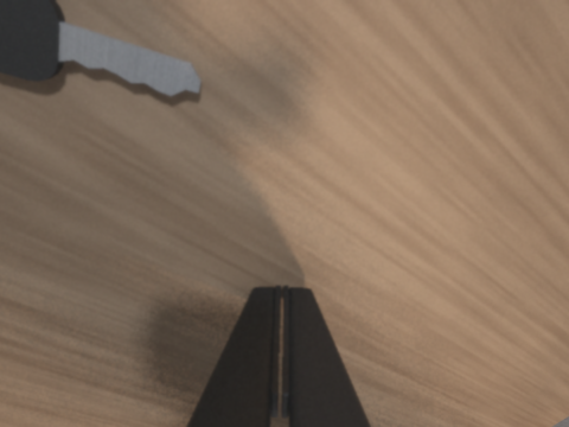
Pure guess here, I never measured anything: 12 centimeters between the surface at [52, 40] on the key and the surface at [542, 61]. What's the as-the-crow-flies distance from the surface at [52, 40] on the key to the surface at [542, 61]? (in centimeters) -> Approximately 12.2 centimeters
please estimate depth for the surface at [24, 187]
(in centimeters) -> Approximately 9.3 centimeters
